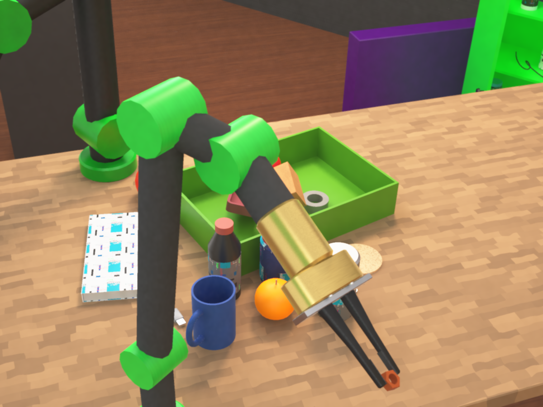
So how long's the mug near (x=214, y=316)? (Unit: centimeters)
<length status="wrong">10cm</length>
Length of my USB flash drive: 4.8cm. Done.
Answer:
11.7cm
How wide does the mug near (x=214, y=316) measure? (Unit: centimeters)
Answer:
6.7cm
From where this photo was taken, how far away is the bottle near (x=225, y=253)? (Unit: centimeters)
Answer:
117.1cm
